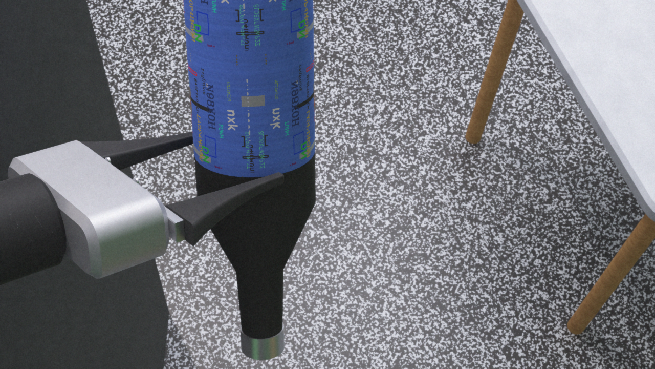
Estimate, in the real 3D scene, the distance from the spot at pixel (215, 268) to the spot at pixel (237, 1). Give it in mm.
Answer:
Around 1210 millimetres.
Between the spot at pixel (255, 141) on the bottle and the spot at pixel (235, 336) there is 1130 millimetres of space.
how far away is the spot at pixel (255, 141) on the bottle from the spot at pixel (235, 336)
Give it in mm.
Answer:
1130 millimetres.
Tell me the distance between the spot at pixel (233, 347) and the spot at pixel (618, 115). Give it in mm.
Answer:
Around 711 millimetres.
